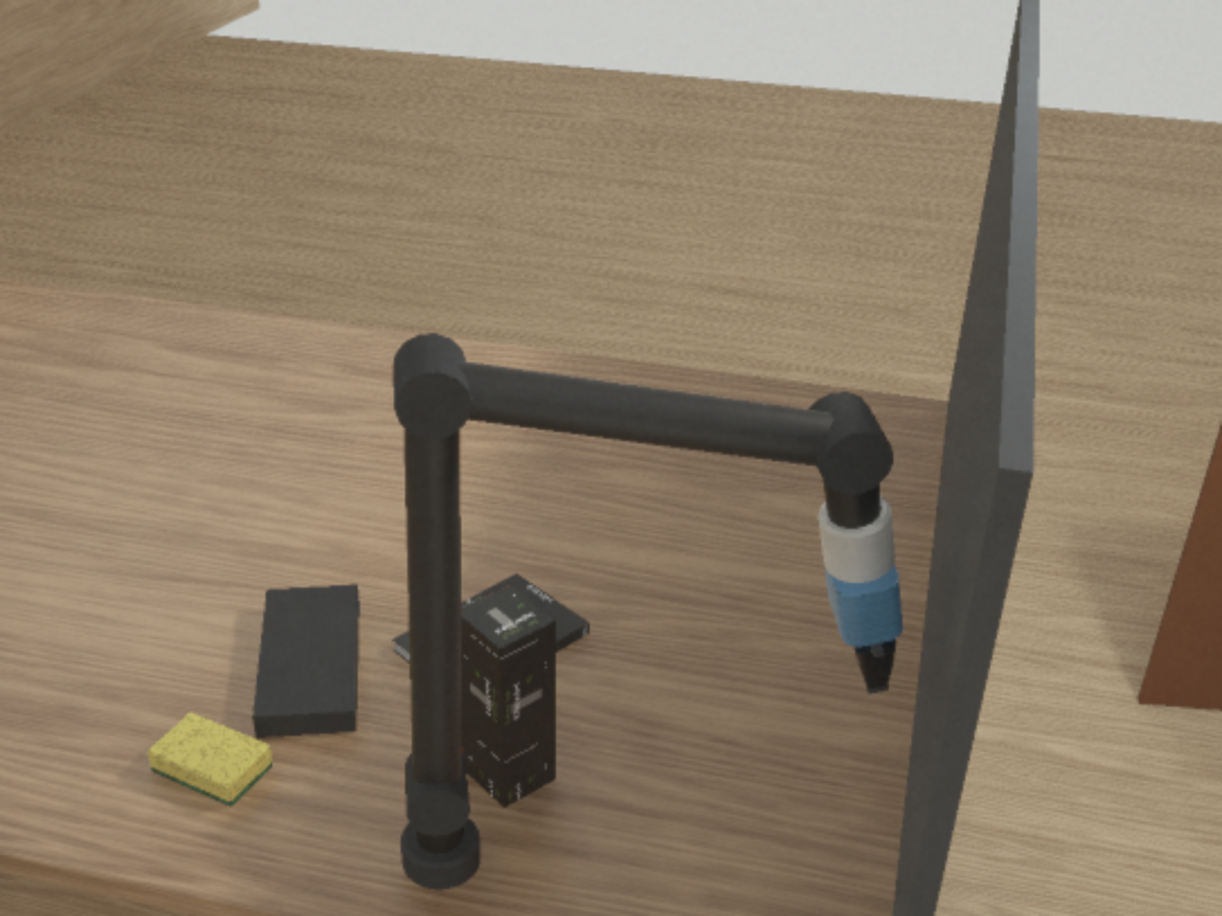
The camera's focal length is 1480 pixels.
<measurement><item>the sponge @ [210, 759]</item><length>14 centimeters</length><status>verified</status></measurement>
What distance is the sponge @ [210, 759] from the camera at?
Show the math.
Actual span ≈ 14.0 cm (given)
Edge pixels: (162, 737), (257, 779)
Span in the image = √((257 - 162)² + (779 - 737)²) = 104 px
Depth = focal length × actual span / span in the image = 1480 × 14.0 / 104 = 199.2 cm
